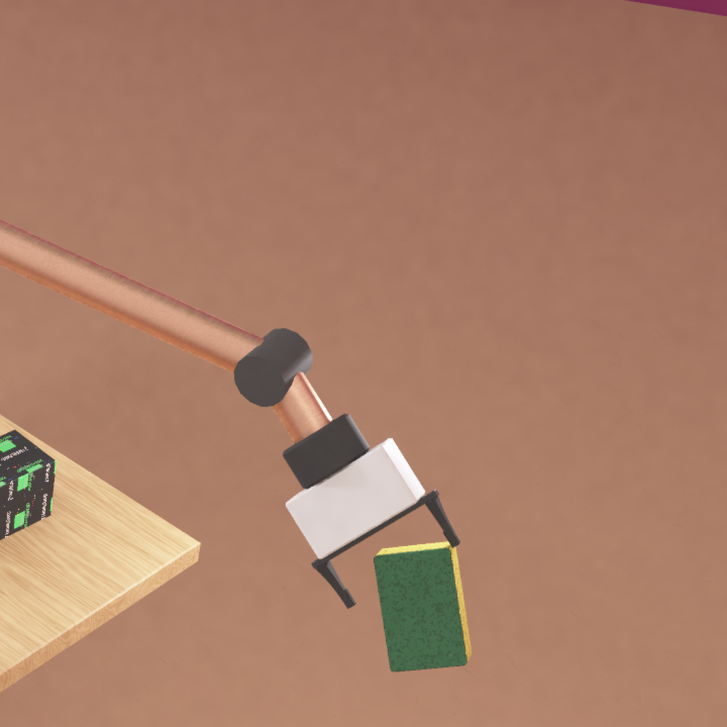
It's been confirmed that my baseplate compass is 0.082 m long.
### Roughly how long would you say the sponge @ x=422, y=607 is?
Approx. 0.11 m.

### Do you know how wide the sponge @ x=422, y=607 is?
Approx. 0.07 m.

